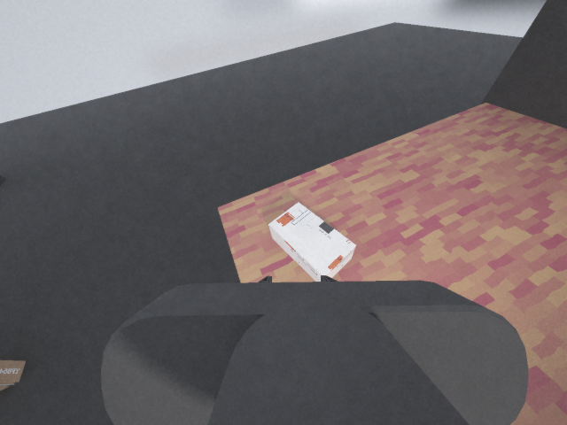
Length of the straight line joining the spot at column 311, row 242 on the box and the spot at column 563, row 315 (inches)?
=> 15.4
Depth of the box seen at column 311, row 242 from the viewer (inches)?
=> 14.2
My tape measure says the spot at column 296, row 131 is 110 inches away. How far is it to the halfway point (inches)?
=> 55
